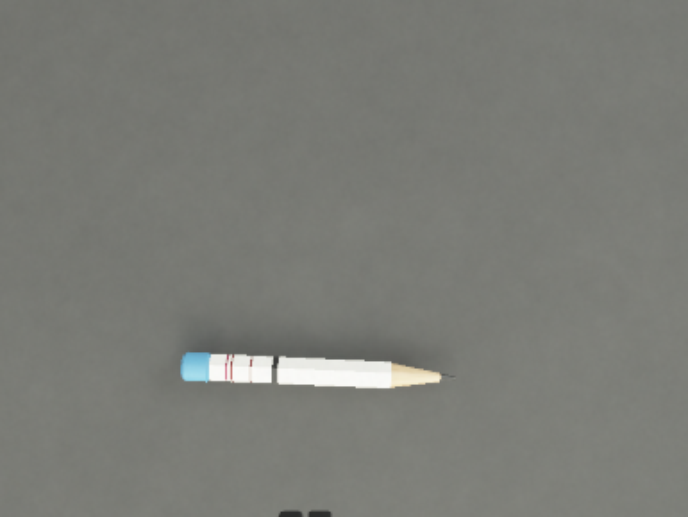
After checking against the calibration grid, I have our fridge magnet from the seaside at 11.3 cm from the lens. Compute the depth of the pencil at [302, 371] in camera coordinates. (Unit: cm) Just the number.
19.3

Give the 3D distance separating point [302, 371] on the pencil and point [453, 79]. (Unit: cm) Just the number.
9.9

